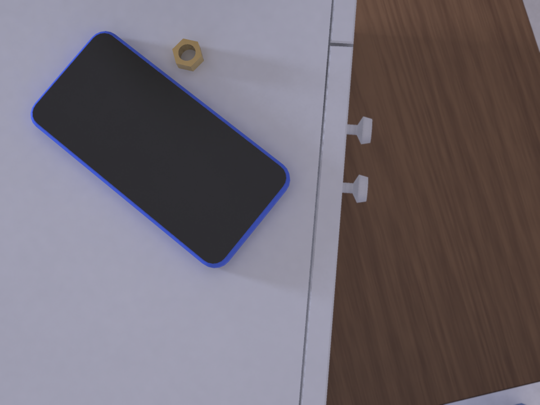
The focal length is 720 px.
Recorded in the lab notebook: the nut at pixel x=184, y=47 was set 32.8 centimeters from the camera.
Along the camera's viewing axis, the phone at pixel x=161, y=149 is 31.8 centimeters out.
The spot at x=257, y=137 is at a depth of 32.2 centimeters.
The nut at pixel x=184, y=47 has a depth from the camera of 32.8 centimeters.
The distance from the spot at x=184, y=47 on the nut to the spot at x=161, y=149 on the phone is 4.9 centimeters.
